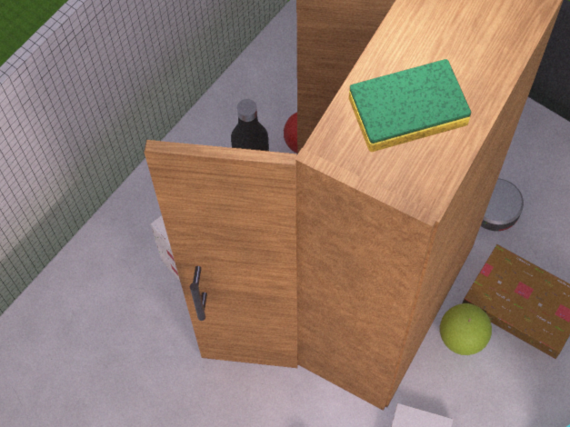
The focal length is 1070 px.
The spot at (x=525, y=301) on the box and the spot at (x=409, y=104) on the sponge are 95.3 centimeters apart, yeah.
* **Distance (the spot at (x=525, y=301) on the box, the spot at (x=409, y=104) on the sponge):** 95.3 centimeters
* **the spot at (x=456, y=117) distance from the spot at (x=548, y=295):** 95.2 centimeters
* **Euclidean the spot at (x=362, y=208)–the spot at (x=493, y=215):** 95.3 centimeters
